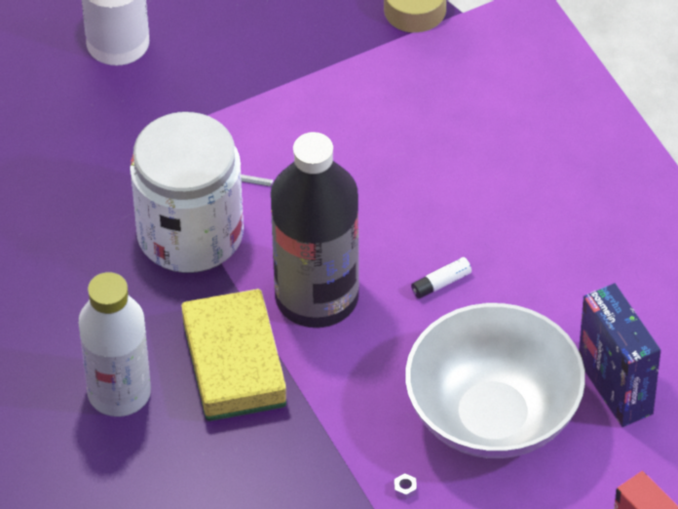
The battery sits 2.7 meters from the camera.
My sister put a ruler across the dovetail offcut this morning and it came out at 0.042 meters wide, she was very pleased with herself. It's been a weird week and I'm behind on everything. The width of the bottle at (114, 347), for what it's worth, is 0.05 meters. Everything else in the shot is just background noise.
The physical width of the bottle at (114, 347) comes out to 0.05 meters.
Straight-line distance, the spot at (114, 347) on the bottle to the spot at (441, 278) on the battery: 0.3 meters.
